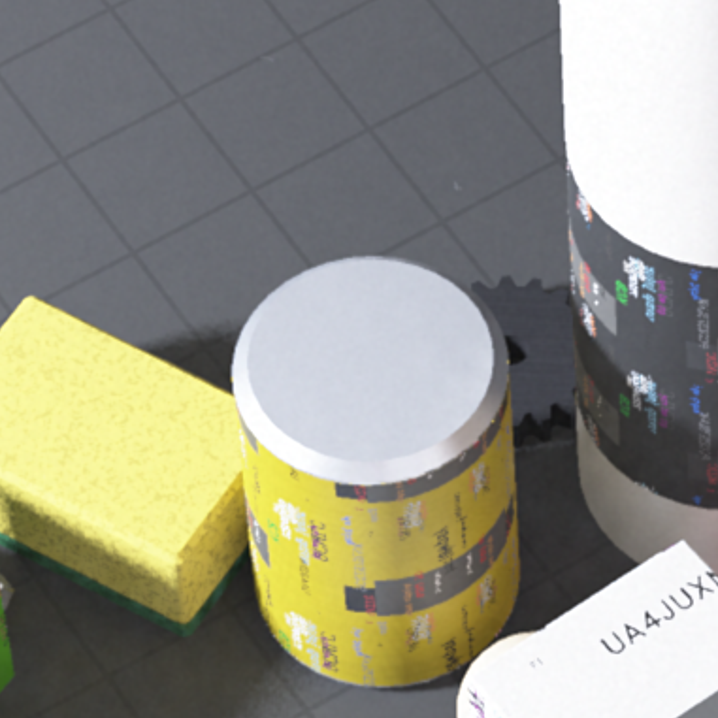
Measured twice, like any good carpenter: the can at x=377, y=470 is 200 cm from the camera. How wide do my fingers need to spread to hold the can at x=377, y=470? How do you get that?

Distance ≈ 200.0 cm (given)
Edge pixels: (243, 480), (512, 463)
Span in pixels = sqrt((512 - 243)^2 + (480 - 463)^2) = 270 px
Focal length ≈ 6950 px
True span = distance * span in pixels / focal length = 200.0 * 270 / 6950 = 7.8 cm
